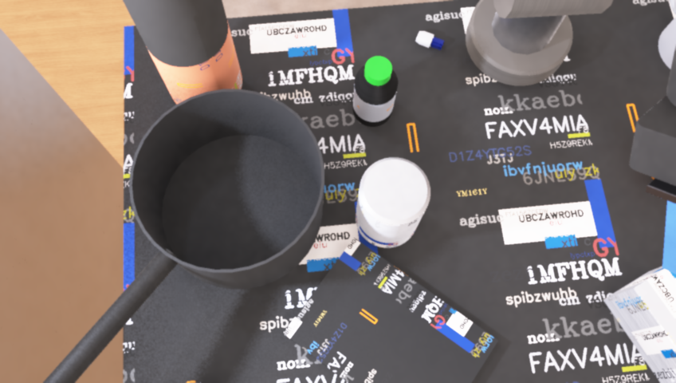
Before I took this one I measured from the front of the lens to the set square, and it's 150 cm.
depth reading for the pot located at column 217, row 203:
76.3 cm.
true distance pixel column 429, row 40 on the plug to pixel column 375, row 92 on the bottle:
15.3 cm.
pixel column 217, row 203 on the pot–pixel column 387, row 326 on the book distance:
24.7 cm.
